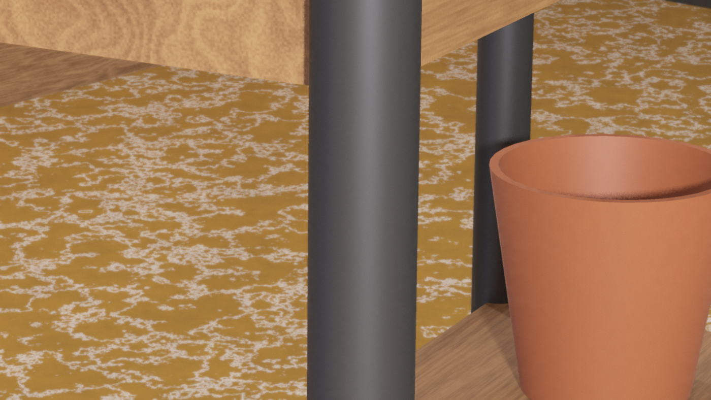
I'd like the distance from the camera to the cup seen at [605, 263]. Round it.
Around 88cm.

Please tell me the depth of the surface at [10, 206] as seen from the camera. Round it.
Depth: 417cm.

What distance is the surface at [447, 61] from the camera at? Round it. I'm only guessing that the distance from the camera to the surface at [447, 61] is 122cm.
The camera is 506cm from the surface at [447, 61].

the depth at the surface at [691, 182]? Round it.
93cm or so.

